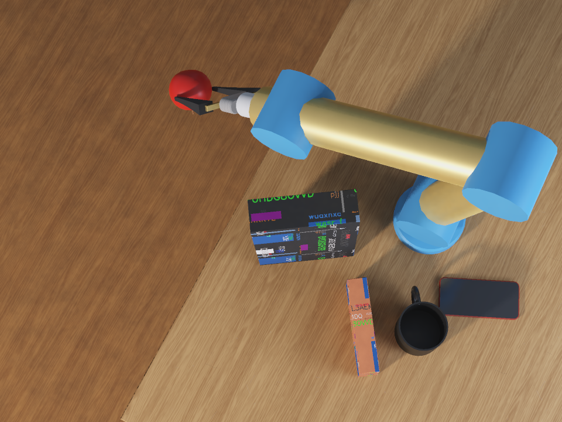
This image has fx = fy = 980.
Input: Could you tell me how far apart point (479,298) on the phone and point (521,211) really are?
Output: 0.49 m.
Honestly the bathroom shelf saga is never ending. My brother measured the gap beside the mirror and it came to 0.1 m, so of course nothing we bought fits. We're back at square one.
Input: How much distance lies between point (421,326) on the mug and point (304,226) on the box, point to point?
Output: 0.39 m.
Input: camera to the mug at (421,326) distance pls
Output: 1.9 m.
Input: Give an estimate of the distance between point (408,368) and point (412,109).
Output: 0.53 m.
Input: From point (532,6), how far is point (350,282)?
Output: 0.72 m.
